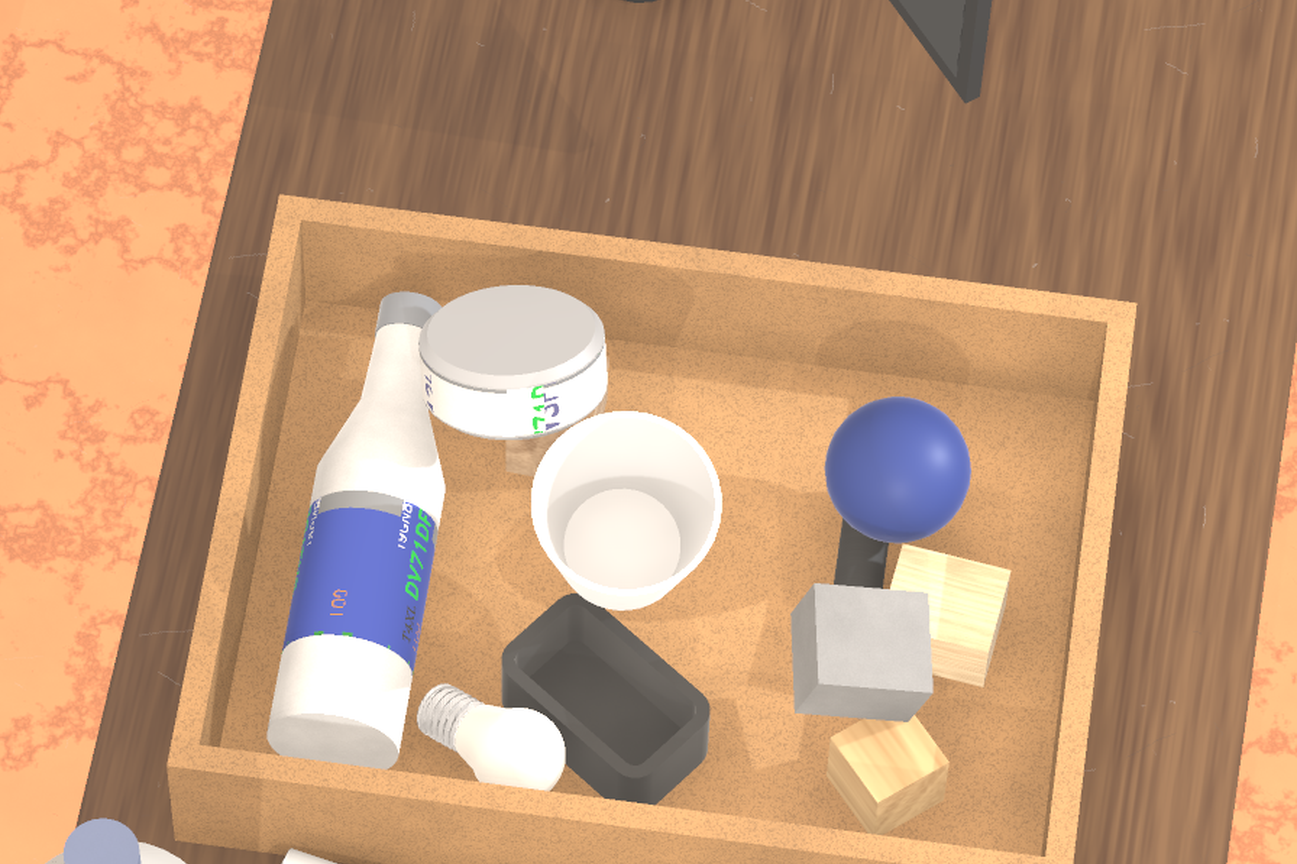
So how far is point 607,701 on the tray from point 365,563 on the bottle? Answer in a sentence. I'd say 0.13 metres.
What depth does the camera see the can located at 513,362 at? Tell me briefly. Estimated at 2.71 metres.
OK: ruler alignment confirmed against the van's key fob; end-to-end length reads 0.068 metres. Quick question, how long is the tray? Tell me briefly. About 0.1 metres.
